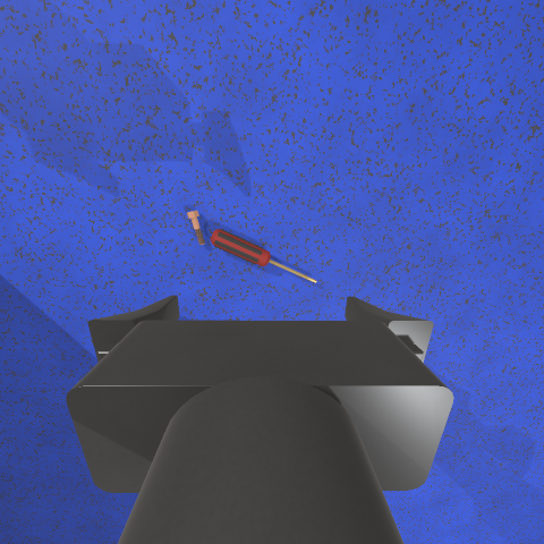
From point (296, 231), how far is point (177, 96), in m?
0.15 m
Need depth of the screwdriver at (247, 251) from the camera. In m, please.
0.218 m
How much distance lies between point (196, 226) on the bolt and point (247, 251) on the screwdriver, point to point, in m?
0.053 m
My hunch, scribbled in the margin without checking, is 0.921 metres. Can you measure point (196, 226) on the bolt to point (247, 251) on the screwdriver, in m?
0.053 m
